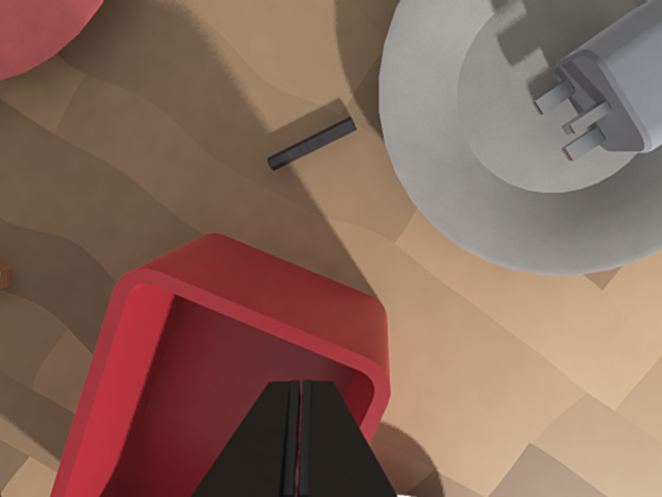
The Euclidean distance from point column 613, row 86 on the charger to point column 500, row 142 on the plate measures 5.3 cm.
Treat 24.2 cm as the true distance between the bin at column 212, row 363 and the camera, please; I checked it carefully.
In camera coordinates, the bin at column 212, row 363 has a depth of 24.2 cm.
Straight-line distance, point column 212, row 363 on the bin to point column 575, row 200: 18.1 cm.
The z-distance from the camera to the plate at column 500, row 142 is 20.8 cm.
